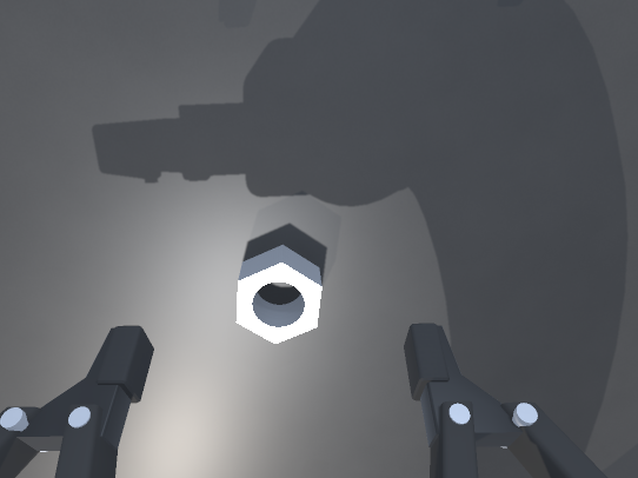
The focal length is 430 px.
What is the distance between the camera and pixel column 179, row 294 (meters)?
Approx. 0.183 meters
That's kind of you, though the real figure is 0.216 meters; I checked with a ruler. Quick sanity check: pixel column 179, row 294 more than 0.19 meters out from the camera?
Yes
